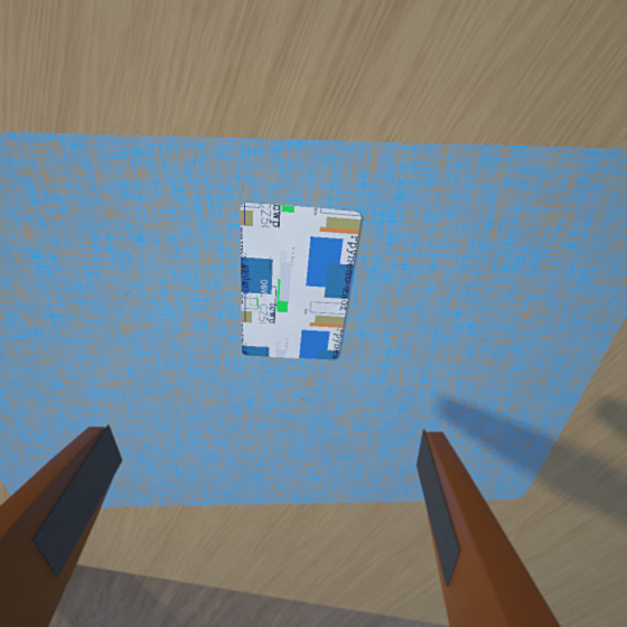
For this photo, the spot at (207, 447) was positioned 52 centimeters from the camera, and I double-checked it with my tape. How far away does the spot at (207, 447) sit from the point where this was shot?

52 centimeters from the camera.

